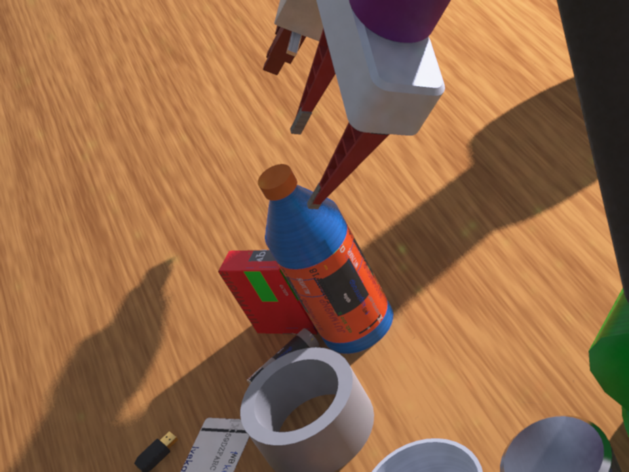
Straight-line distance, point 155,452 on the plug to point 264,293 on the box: 17.1 cm.
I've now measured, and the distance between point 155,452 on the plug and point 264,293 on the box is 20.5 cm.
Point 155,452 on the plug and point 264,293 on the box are 20.5 cm apart.
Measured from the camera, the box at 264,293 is 135.3 cm away.
